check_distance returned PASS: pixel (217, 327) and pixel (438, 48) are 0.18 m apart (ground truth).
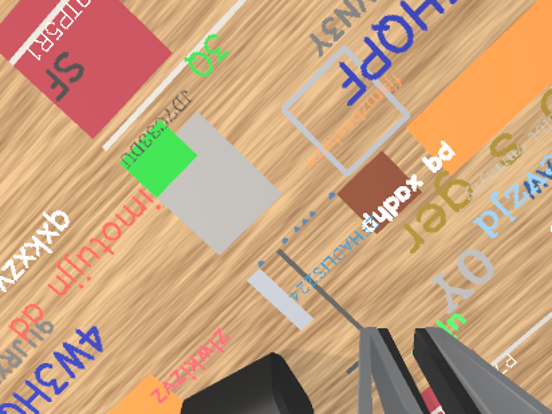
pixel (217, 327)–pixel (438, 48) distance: 0.18 m
